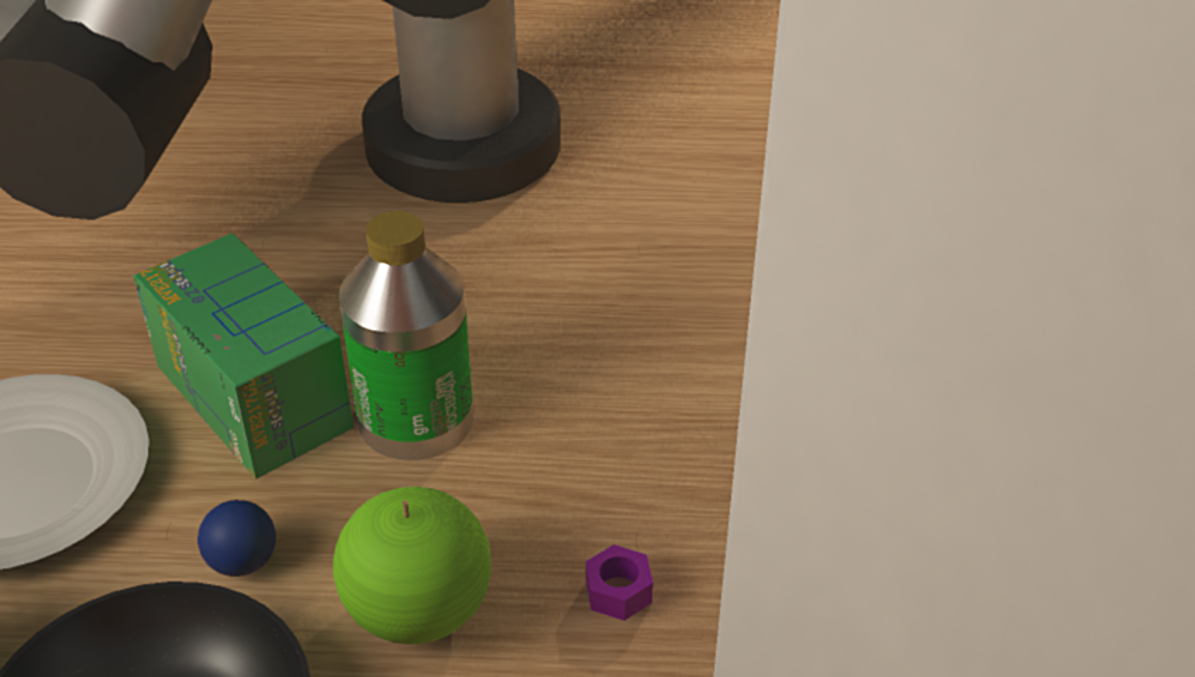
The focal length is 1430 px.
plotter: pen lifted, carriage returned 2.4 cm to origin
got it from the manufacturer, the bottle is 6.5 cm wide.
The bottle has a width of 6.5 cm.
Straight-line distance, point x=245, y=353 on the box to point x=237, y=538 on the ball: 10.5 cm.
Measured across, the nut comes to 3.3 cm.
